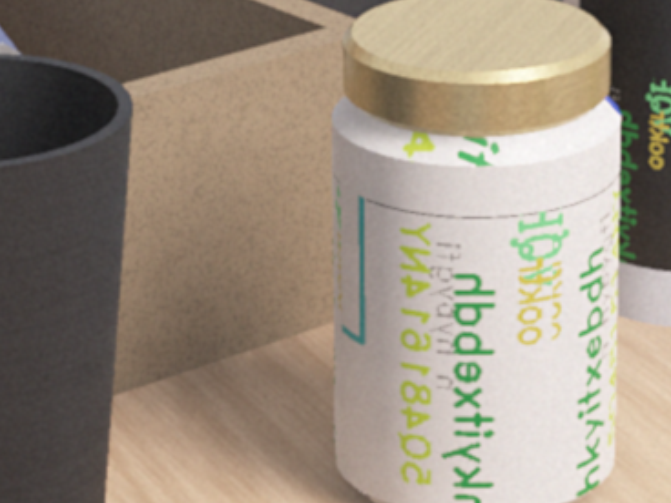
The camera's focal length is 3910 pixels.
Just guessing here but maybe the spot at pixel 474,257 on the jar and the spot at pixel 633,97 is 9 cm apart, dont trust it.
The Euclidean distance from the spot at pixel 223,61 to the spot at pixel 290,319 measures 7 cm.
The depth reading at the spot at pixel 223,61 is 96 cm.
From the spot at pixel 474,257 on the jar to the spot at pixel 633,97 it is 13 cm.
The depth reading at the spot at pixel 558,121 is 85 cm.
